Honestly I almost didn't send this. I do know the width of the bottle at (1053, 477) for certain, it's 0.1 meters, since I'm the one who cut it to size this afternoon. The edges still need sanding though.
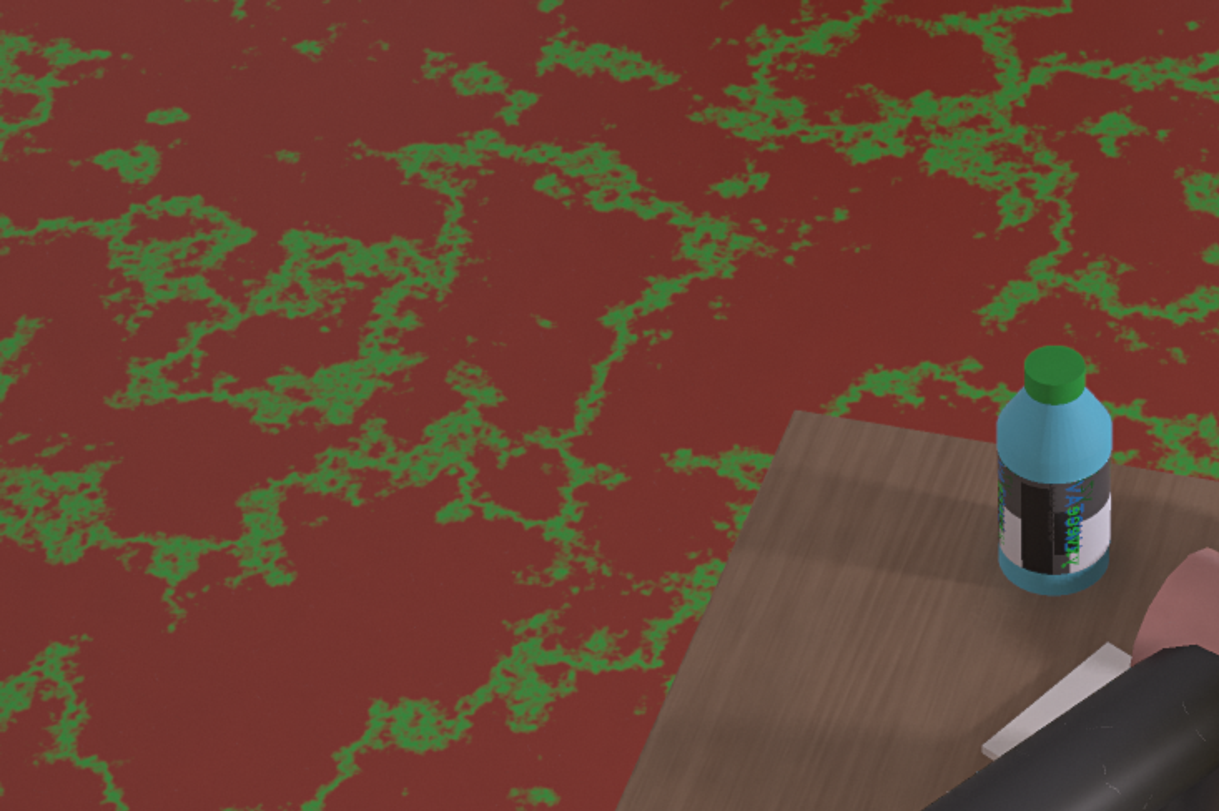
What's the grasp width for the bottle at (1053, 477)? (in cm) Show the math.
Actual span = 10.0 cm (your figure)
There's nothing to calculate: the width is 10.0 cm.
